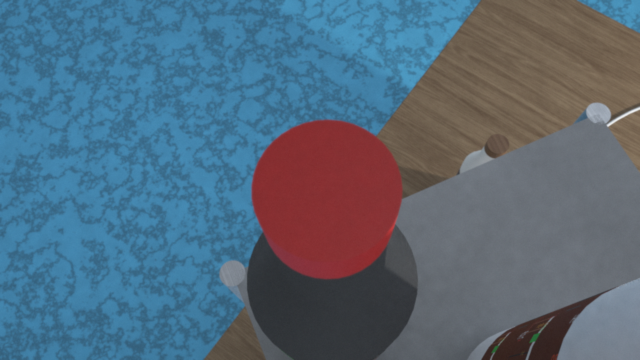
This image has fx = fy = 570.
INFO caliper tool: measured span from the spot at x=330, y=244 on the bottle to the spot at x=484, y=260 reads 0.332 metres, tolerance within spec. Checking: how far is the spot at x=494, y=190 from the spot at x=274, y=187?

0.354 metres

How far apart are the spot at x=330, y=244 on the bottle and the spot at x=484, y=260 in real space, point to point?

0.332 metres

